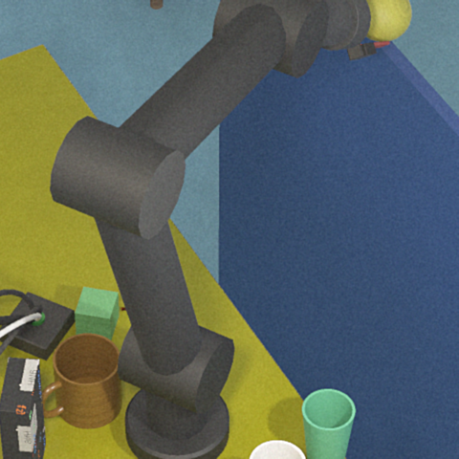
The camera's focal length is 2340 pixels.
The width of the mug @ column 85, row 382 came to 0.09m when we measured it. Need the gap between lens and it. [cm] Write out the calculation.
Physical size = 9.0 cm, as given
Endpoints: (54, 381), (120, 381)
Size in pixels = 120 - 54 = 66 px
Distance from the camera = focal length × physical size / size in pixels = 2340 × 9.0 / 66 = 319.1 cm
